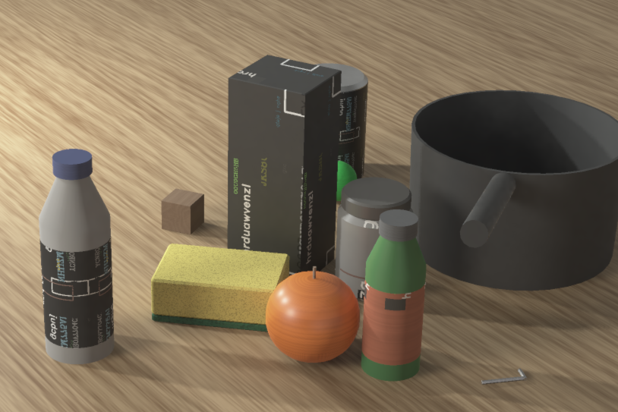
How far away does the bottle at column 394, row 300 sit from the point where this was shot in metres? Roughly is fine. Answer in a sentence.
The bottle at column 394, row 300 has a depth from the camera of 1.19 metres.
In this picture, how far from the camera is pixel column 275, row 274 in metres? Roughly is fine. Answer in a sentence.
Pixel column 275, row 274 sits 1.29 metres from the camera.
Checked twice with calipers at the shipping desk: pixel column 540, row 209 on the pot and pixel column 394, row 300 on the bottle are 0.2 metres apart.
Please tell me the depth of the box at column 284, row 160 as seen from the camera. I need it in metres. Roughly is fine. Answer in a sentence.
The box at column 284, row 160 is at a depth of 1.29 metres.
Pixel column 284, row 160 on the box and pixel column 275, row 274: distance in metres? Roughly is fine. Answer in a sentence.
The vector from pixel column 284, row 160 on the box to pixel column 275, row 274 has a length of 0.1 metres.
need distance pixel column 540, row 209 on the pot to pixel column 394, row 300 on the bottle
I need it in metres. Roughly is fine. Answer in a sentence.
In the real scene, pixel column 540, row 209 on the pot and pixel column 394, row 300 on the bottle are separated by 0.2 metres, point to point.
